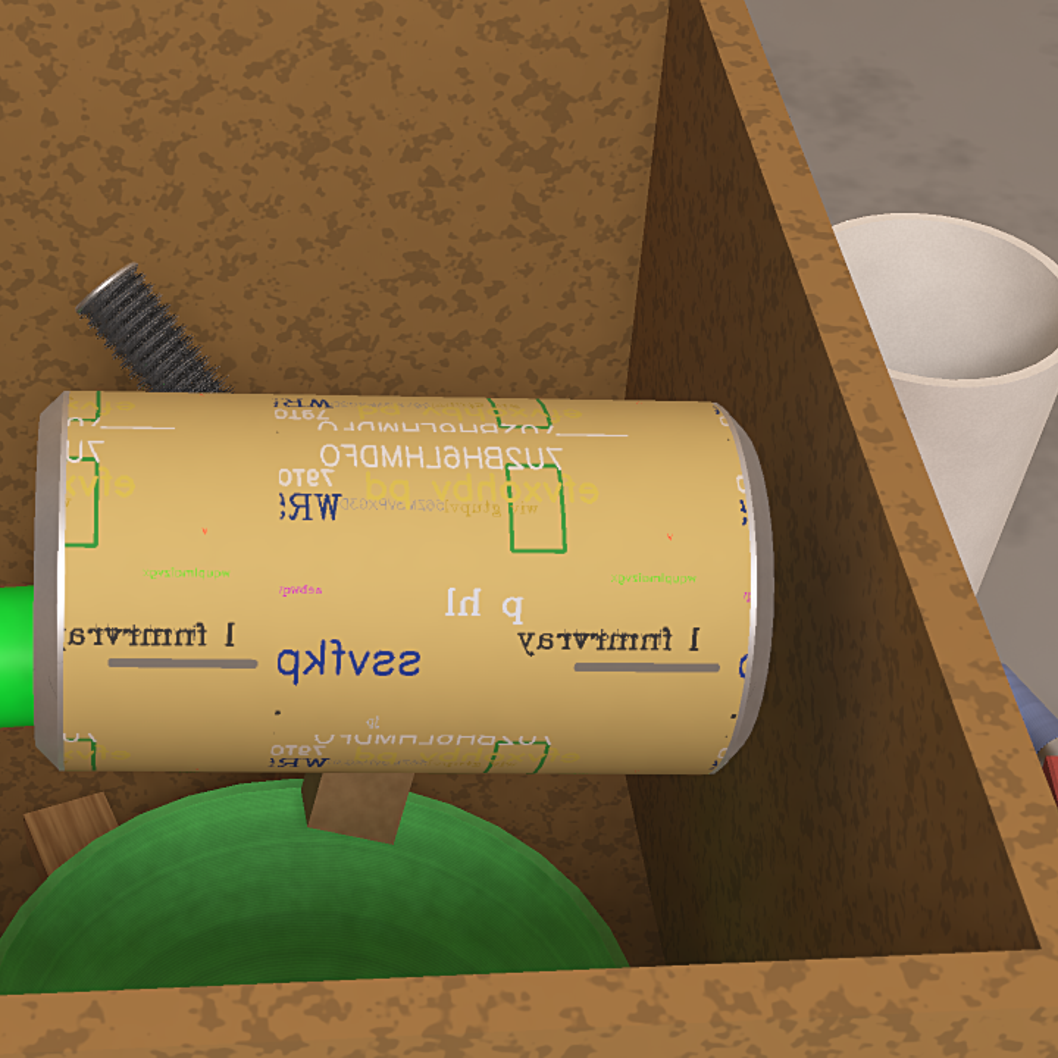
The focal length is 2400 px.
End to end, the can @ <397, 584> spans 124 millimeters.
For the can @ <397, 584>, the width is 65 millimeters.
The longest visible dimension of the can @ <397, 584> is 124 millimeters.
